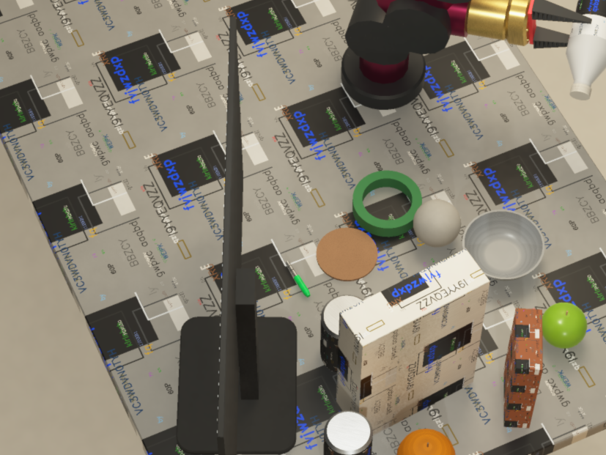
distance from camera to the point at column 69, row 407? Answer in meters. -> 3.37 m
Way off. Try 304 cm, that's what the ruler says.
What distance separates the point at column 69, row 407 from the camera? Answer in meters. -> 3.04 m
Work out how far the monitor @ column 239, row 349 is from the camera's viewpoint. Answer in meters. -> 2.28 m
